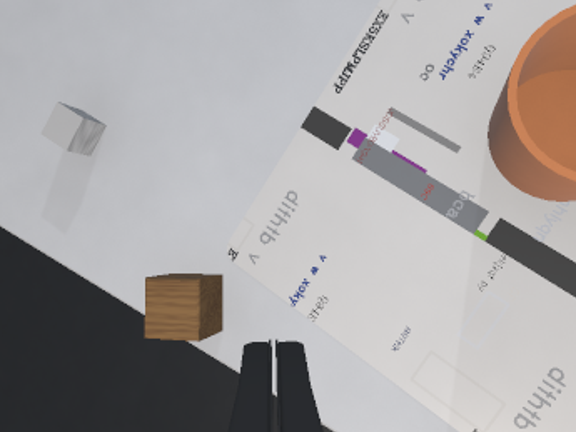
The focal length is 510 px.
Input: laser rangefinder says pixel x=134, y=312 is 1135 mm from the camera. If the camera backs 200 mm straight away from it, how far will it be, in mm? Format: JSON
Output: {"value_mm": 1335}
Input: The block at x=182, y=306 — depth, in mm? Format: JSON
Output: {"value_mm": 265}
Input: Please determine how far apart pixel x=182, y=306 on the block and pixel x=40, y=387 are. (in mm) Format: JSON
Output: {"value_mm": 1132}
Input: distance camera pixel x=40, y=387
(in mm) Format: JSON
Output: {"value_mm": 1199}
